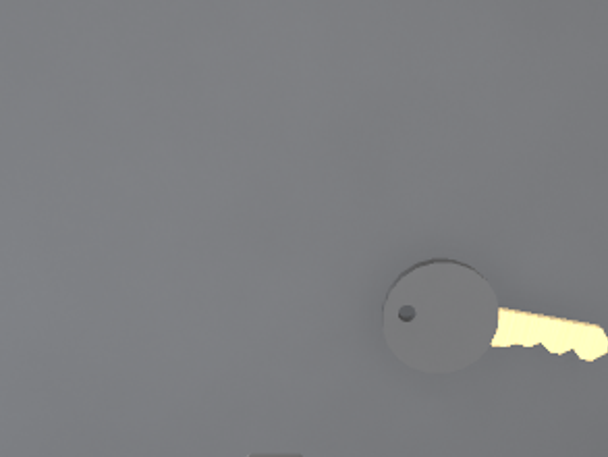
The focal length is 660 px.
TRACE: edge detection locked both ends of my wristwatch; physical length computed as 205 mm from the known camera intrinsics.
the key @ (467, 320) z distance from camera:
145 mm
